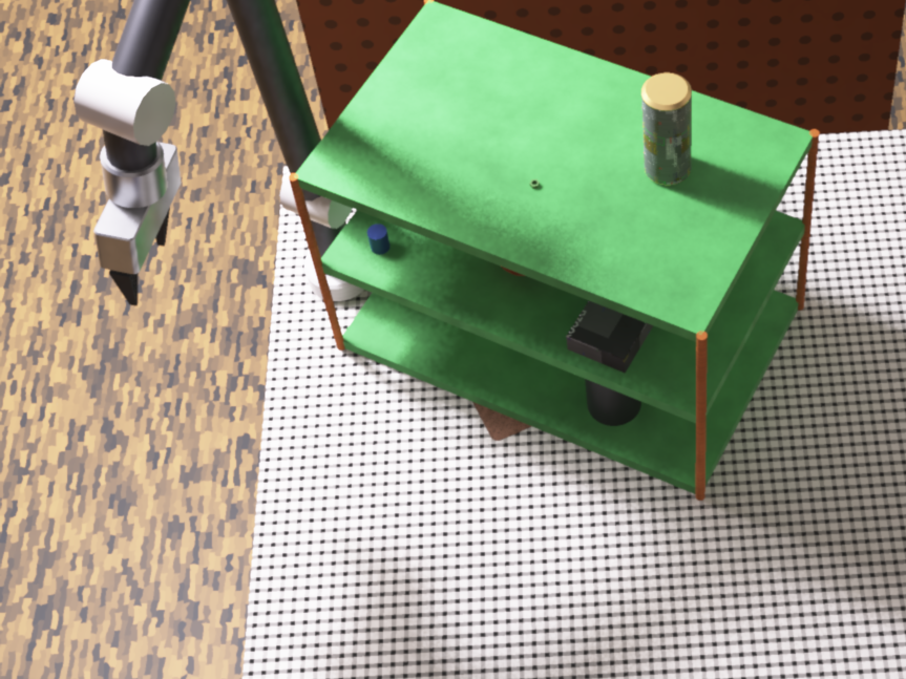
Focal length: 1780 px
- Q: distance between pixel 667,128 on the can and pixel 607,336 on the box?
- 0.27 m
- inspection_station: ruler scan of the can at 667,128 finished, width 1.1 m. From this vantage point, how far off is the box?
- 2.02 m
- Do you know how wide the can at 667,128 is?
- I think there's been a mix-up: it looks like 0.05 m, not 1.1 m.
